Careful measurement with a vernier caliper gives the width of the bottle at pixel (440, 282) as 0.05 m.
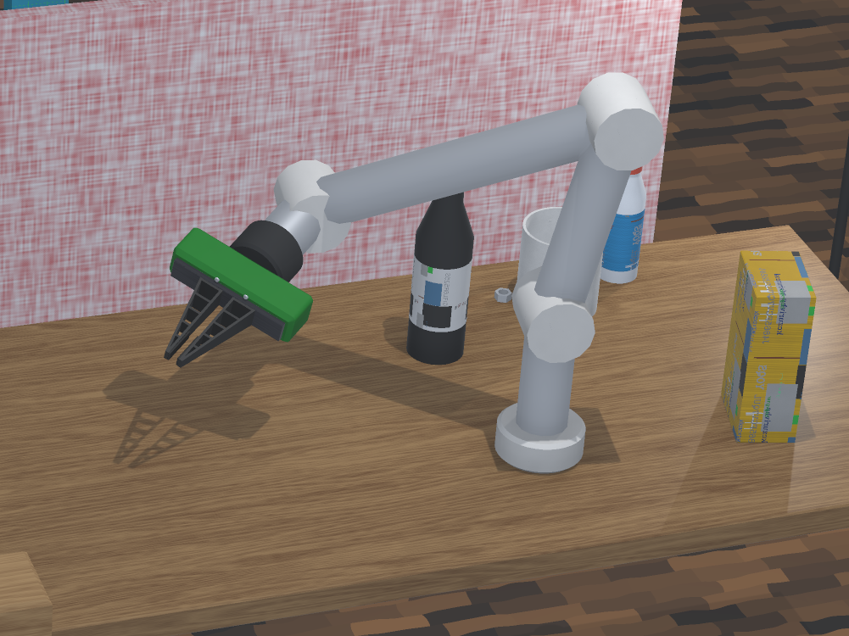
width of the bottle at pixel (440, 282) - 0.05 m
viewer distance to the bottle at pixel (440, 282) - 3.22 m
